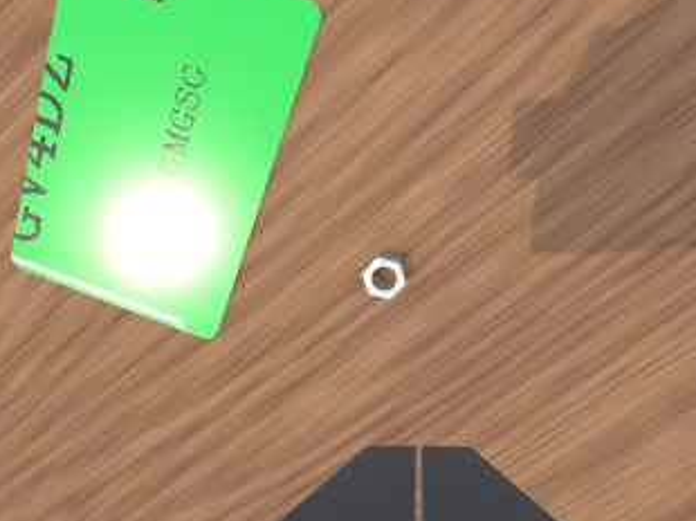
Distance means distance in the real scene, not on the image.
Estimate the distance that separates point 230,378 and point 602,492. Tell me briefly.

About 11.2 cm apart.

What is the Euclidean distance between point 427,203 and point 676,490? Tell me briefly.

Looks like 11.1 cm.

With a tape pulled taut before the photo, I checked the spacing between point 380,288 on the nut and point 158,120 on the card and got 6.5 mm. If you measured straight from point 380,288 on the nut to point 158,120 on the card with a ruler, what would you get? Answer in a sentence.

It looks closer to 6.5 cm, so I'd double-check that 6.5 mm.

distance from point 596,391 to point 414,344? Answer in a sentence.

My estimate is 5.1 cm.

